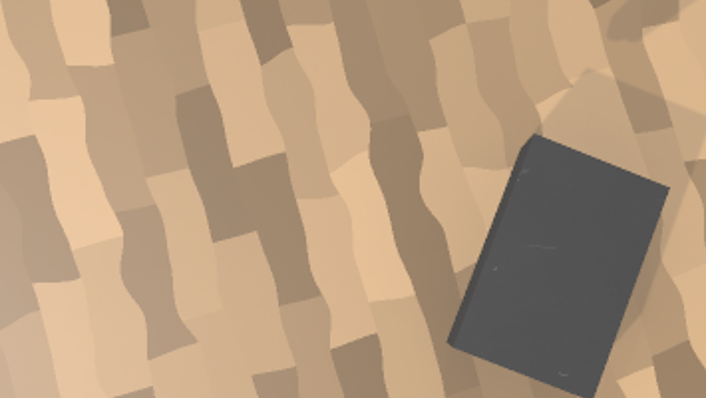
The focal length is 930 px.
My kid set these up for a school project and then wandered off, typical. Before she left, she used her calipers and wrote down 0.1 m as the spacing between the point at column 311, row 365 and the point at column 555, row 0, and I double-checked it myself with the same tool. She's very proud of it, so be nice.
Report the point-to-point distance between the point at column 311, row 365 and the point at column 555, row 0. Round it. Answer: I'll go with the given 0.1 m.
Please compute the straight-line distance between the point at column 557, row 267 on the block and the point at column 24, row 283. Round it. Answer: 0.11 m
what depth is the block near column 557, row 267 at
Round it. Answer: The camera is 0.19 m from the block near column 557, row 267.
